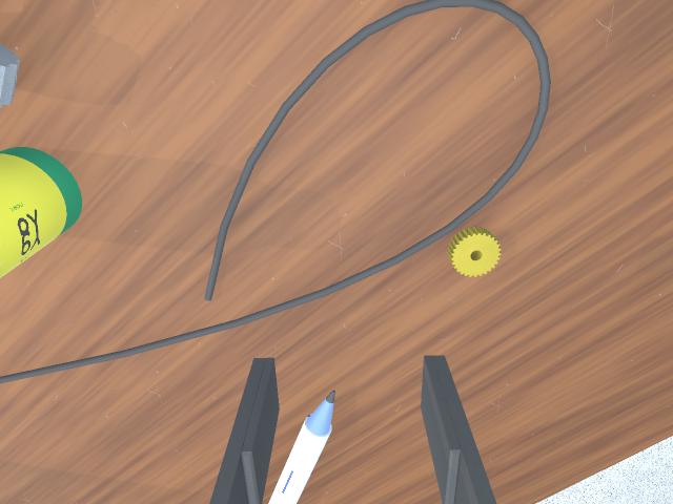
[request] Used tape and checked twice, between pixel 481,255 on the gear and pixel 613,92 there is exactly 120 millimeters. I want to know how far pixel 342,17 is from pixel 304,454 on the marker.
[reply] 313 millimeters.
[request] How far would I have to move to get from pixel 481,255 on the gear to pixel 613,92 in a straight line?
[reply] 120 millimeters.
